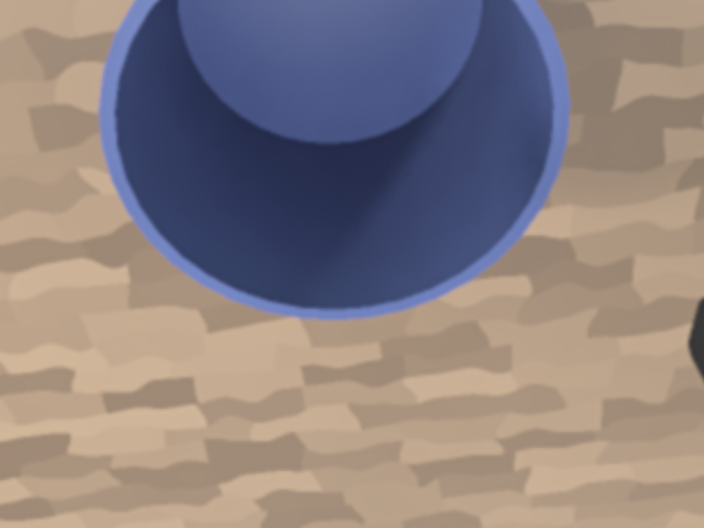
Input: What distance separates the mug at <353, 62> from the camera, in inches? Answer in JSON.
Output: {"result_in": 8.8}
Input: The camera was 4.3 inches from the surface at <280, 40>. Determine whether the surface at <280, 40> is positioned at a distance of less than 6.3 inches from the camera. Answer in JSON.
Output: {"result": true}
